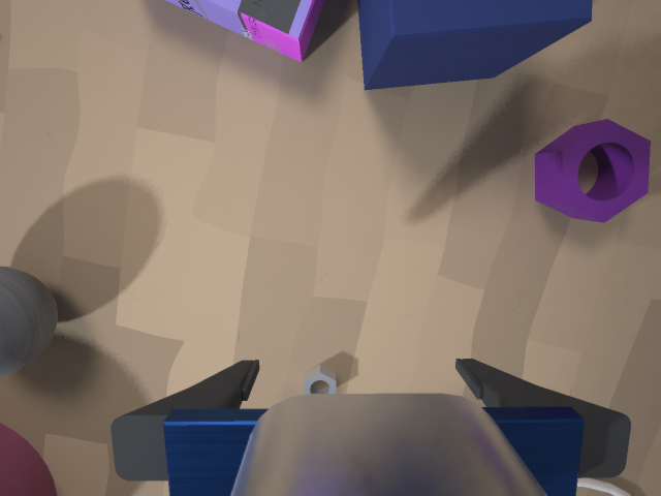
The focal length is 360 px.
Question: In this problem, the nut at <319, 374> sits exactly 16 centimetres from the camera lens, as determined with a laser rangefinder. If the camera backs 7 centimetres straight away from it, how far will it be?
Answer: 23 centimetres.

